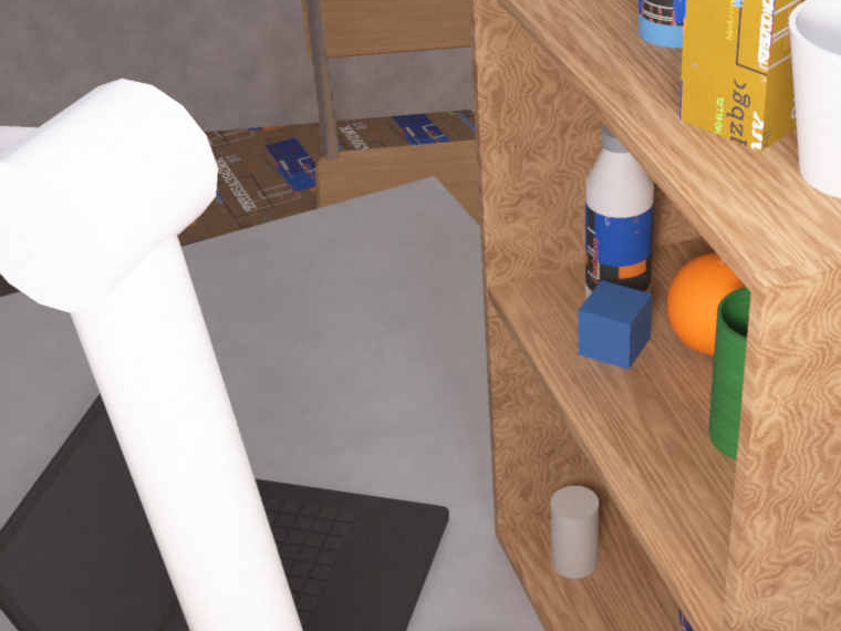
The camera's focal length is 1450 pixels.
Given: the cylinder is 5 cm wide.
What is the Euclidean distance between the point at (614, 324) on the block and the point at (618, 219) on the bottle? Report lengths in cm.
It comes to 10 centimetres.
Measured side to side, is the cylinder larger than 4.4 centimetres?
Yep.
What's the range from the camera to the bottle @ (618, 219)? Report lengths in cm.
133.8 centimetres from the camera.
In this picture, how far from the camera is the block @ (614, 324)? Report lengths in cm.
It's 131.2 centimetres away.
